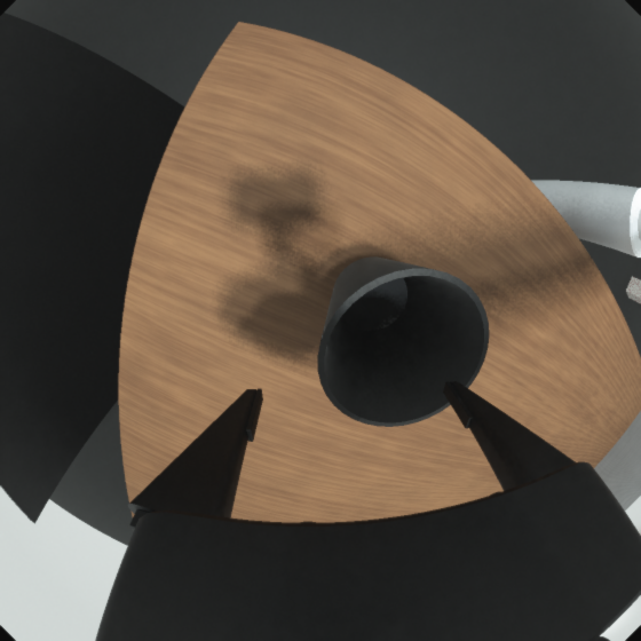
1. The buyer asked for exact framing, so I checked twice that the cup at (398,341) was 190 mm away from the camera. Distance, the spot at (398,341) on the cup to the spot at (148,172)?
726 mm
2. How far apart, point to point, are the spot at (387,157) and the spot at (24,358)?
685 mm
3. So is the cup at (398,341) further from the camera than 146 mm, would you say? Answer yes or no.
yes
